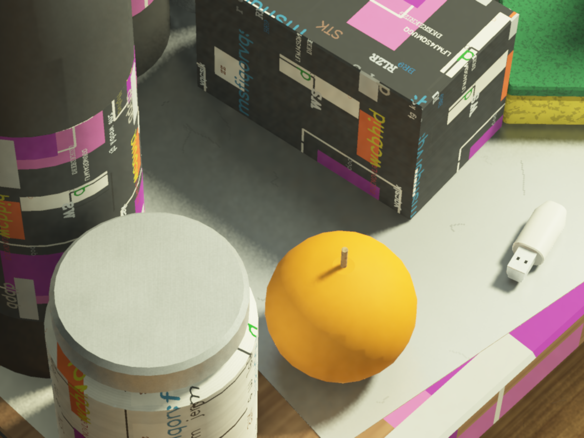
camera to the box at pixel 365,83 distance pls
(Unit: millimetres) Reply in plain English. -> Depth: 807 mm.
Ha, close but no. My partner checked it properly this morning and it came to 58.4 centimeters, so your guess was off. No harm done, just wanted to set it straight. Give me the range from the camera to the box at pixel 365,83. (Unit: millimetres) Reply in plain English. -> That's 584 mm.
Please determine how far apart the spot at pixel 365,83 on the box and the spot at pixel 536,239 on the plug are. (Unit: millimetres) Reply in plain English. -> 71 mm
